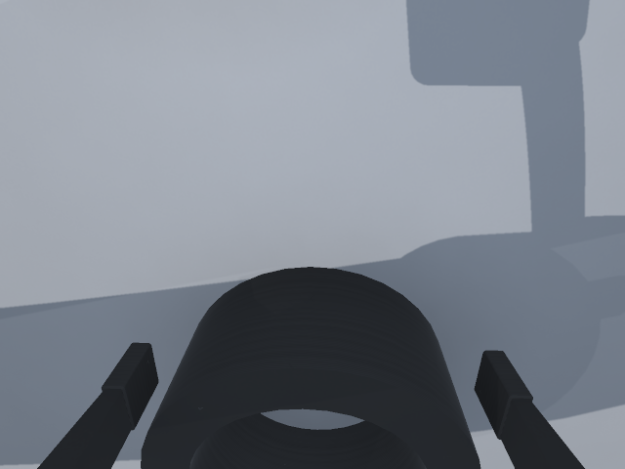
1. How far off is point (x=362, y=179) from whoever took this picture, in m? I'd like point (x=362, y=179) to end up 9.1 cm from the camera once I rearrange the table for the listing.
Approximately 0.122m
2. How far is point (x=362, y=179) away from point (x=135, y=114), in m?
Approximately 0.073m
